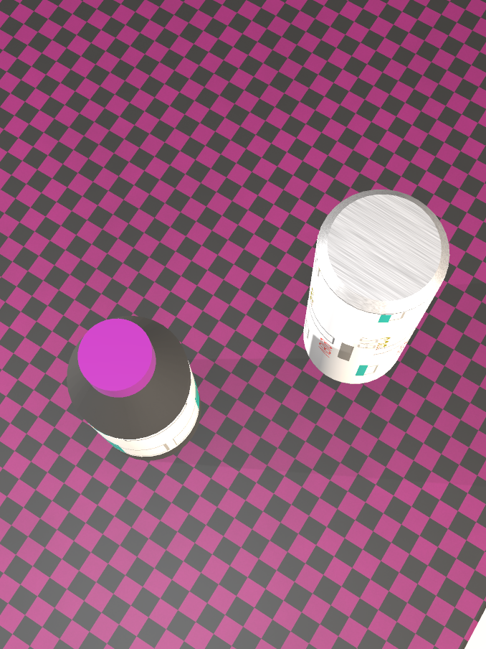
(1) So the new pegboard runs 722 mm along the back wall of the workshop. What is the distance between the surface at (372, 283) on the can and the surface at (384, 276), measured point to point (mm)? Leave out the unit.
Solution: 6
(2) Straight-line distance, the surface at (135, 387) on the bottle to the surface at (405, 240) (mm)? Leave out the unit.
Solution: 123
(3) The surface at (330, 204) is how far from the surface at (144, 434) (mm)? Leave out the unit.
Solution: 185
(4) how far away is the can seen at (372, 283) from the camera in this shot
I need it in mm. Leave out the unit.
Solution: 351
